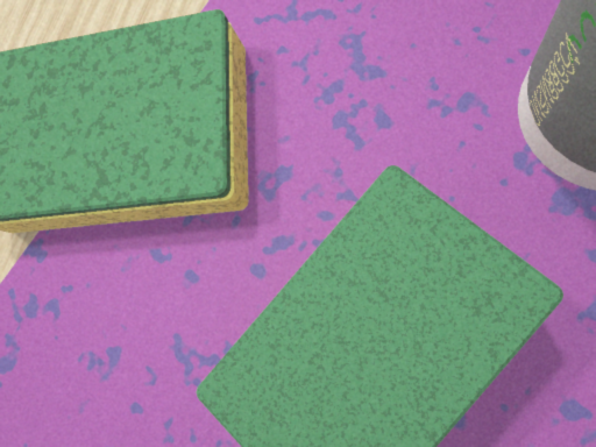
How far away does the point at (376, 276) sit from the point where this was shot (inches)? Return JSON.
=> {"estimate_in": 5.3}
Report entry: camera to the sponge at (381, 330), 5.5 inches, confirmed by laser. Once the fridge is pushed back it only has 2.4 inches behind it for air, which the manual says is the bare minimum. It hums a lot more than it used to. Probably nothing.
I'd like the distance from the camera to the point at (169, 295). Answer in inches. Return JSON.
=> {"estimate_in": 8}
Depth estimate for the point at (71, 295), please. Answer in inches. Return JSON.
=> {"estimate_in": 8.4}
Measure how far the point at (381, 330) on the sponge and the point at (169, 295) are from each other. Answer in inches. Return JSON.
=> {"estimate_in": 3.9}
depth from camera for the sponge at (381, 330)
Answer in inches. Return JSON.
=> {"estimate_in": 5.5}
